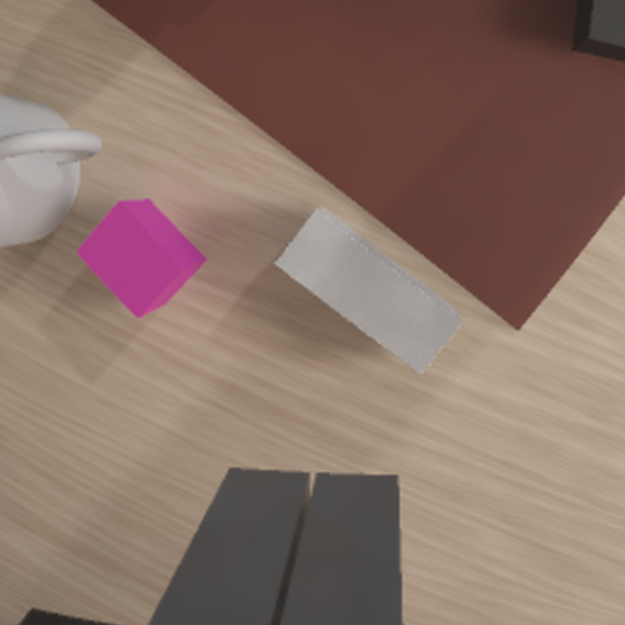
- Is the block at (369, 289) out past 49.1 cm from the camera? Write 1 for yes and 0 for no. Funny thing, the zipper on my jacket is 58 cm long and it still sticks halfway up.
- 0
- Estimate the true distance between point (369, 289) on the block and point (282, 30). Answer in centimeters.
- approx 14.6 cm
